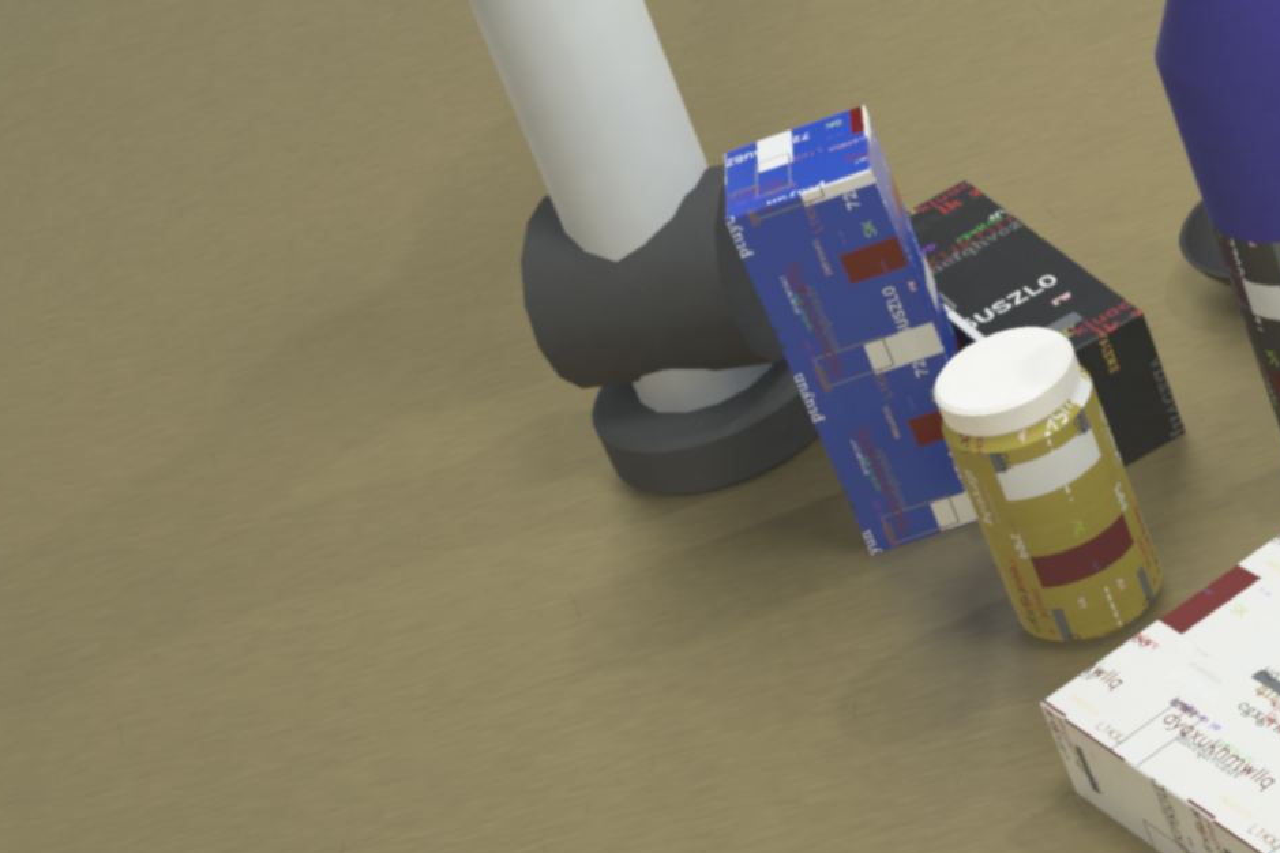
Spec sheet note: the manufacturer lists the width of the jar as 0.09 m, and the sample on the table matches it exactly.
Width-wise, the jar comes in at 0.09 m.
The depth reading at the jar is 1.87 m.
